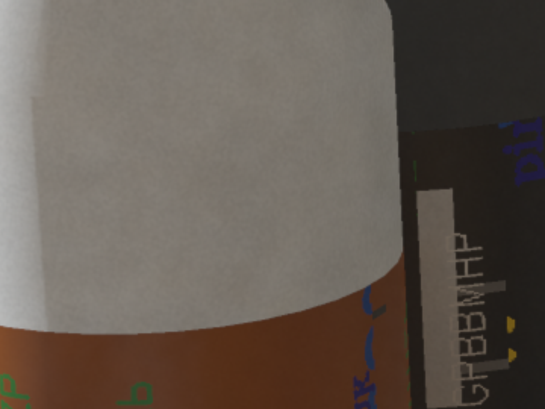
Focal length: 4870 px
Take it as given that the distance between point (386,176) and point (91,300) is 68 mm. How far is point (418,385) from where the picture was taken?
1059 mm
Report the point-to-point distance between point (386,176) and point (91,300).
68 mm
